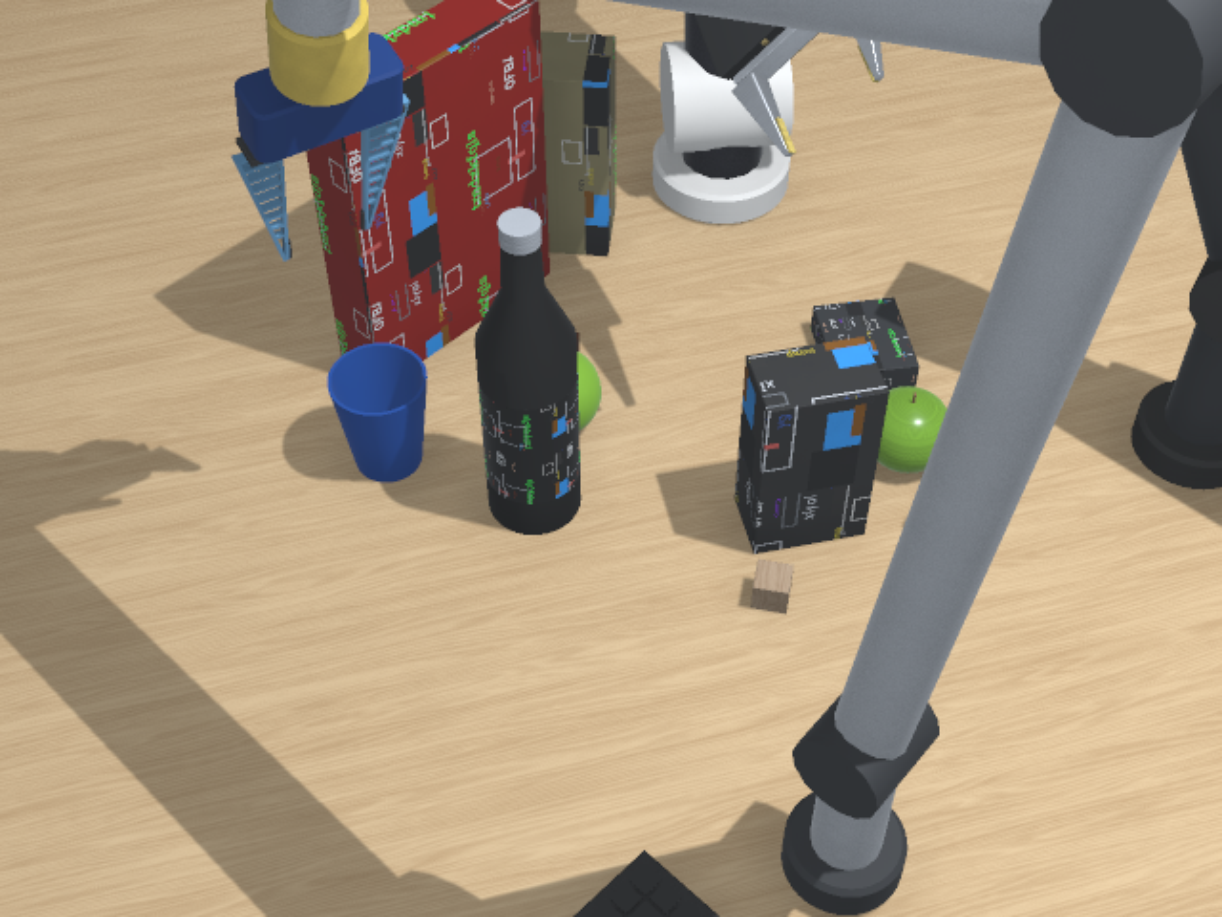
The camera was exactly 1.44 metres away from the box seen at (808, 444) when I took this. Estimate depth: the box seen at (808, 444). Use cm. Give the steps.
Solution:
Distance from the camera ≈ 144.0 cm (as stated)
So the depth is 144.0 cm.
